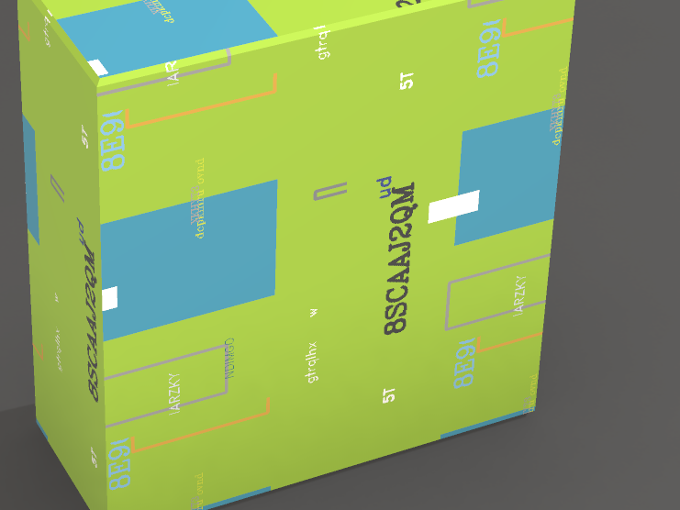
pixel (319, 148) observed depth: 0.4m
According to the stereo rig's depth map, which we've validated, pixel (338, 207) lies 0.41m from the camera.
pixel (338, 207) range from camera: 0.41m
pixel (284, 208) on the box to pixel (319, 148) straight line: 0.01m
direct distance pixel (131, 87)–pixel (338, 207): 0.04m
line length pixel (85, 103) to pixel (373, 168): 0.05m
